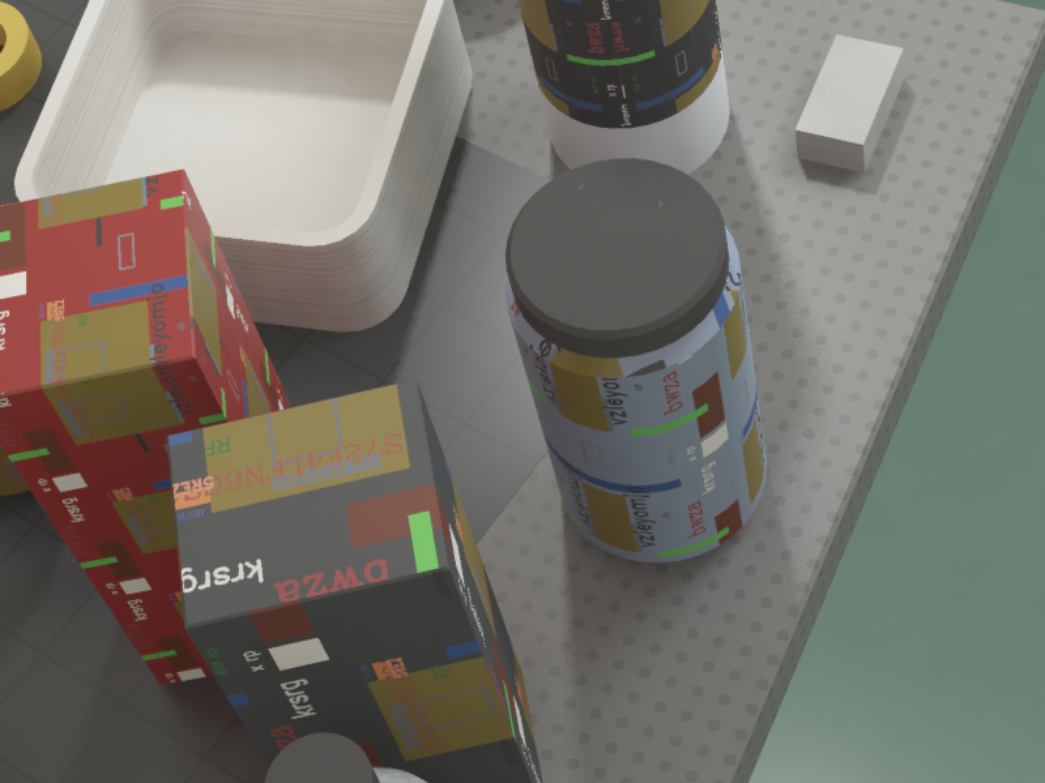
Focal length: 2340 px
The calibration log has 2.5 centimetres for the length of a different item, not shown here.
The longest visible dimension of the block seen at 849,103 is 5.6 centimetres.
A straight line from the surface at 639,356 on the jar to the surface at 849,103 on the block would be 23.8 centimetres long.
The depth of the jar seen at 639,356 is 75.2 centimetres.
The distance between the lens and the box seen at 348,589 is 64.9 centimetres.
